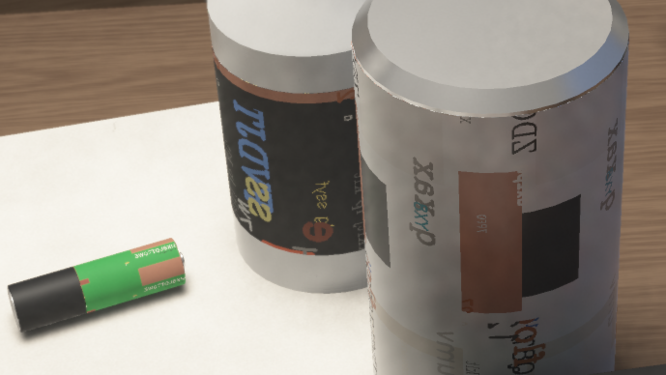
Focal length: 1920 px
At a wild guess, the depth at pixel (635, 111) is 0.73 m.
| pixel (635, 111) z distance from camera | 0.623 m |
